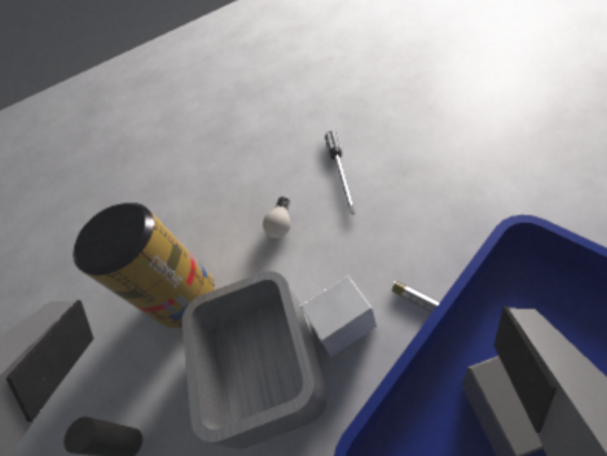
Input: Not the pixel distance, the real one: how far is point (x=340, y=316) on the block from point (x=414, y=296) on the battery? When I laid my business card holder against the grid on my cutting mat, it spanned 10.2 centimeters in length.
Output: About 7.4 centimeters.
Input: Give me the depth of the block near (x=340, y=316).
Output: Its depth is about 31.5 centimeters.
